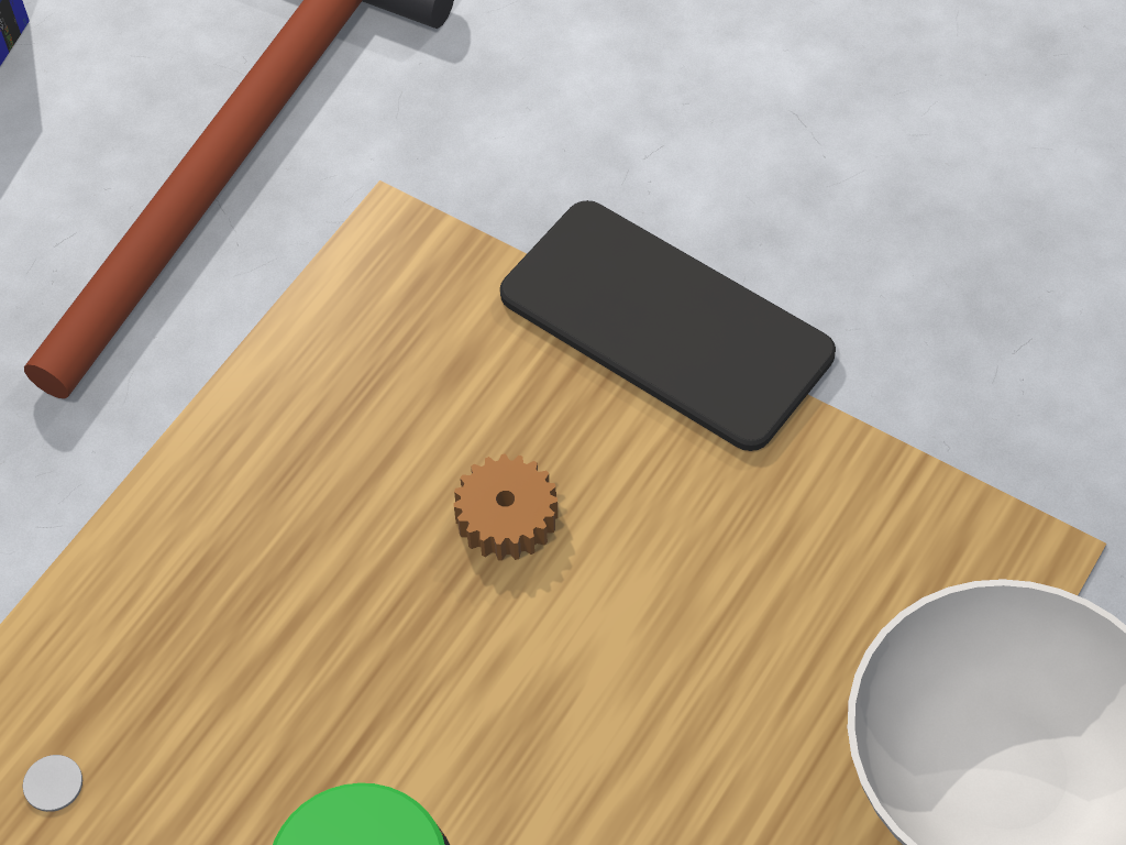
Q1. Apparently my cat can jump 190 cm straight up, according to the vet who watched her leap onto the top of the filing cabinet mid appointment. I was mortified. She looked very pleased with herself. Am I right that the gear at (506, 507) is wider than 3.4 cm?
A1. yes

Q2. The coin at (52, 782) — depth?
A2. 87.5 cm

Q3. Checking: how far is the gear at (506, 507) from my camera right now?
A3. 92.7 cm

